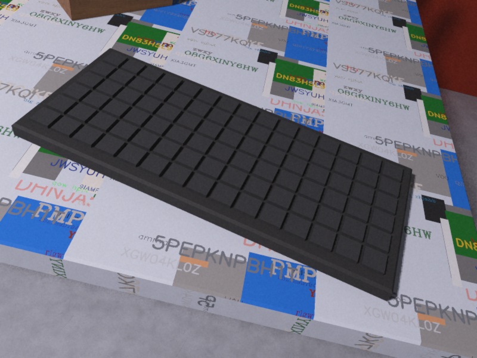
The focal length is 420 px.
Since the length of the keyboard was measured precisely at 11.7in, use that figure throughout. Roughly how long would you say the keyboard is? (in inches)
11.7in.
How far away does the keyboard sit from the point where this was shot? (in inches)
12.8in.
